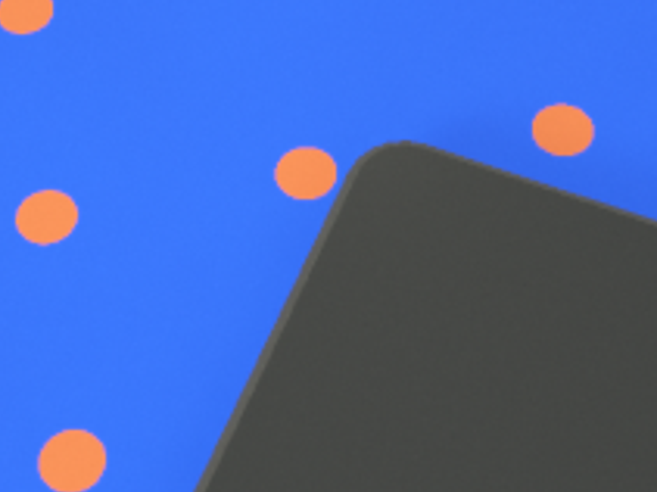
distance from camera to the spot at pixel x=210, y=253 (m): 0.24
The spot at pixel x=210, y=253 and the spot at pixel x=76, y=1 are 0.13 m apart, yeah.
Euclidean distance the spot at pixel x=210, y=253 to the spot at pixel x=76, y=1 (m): 0.13
